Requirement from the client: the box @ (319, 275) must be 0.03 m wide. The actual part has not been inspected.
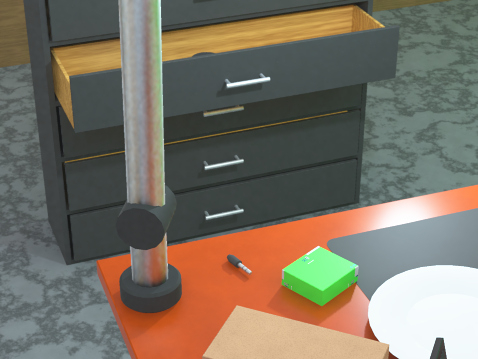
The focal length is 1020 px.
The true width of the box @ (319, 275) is 0.09 m.
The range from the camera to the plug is 1.57 m.
